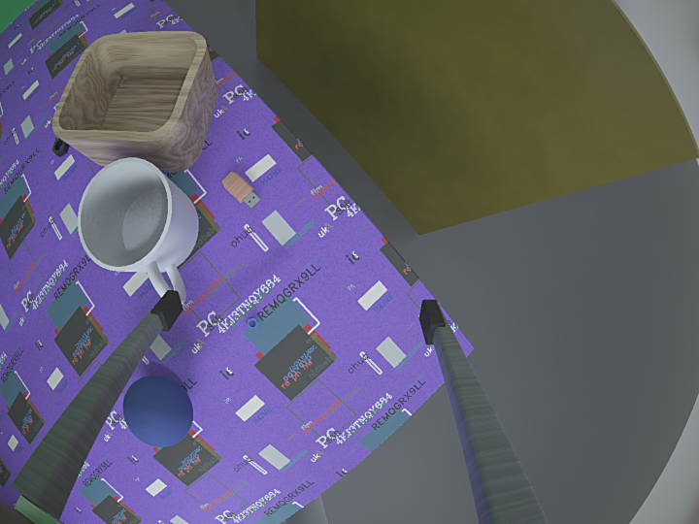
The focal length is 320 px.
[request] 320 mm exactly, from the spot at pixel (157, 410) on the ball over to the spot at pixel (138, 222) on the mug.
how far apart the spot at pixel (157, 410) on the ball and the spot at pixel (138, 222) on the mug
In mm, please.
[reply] 320 mm
